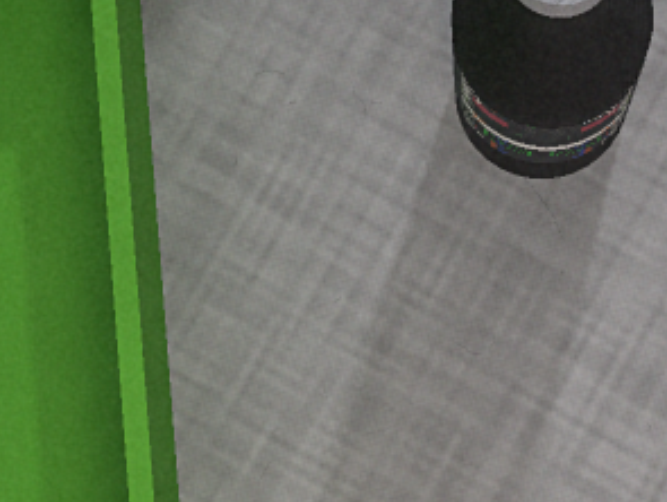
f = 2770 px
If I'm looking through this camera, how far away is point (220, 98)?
37.9 inches.
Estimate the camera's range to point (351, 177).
37.7 inches.
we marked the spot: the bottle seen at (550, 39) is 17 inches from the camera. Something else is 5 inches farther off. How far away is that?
22 inches.
